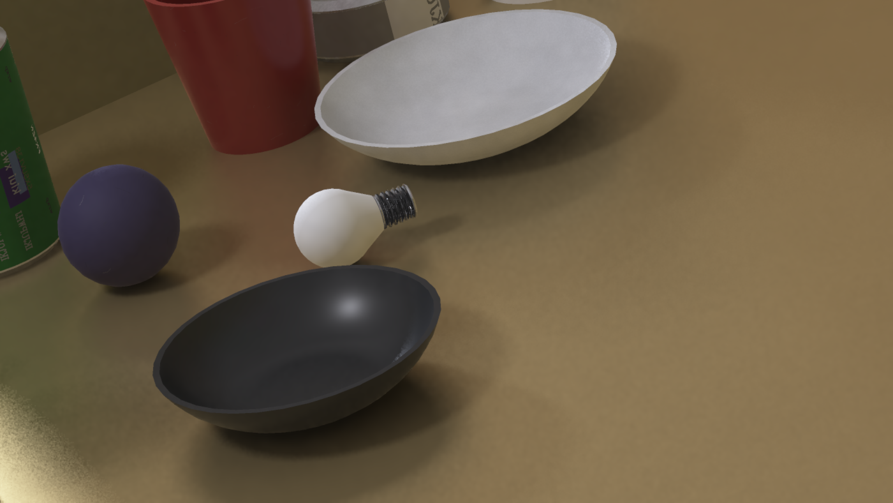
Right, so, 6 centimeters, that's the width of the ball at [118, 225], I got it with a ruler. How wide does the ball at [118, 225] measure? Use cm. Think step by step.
Actual span ≈ 6.0 cm (your figure)
There's nothing to calculate: the width is 6.0 cm.
